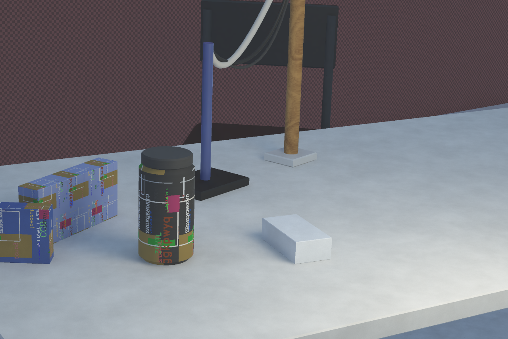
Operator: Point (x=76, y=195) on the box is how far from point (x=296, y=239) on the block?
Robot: 0.32 m
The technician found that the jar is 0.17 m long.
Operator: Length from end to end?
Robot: 0.17 m
